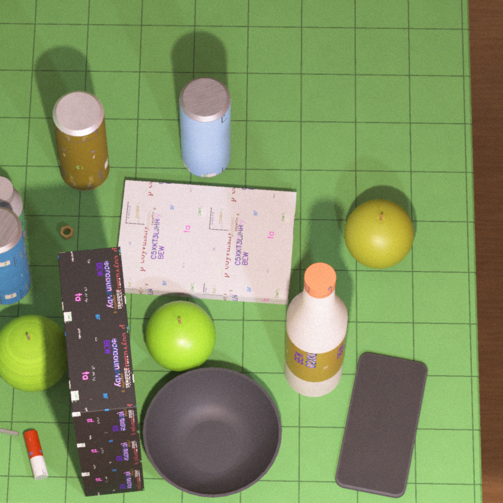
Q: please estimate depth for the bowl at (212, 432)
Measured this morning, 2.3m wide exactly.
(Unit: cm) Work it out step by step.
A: 2.3m can't be right, so I'll go by the picture.
Actual span ≈ 13.8 cm
Edges: (151, 462), (273, 401)
Apparent span = √((273 - 151)² + (462 - 401)²) = 136 px
Focal length ≈ 2470 px
Depth = focal length × actual span / apparent span = 2470 × 13.8 / 136 = 250.6 cm
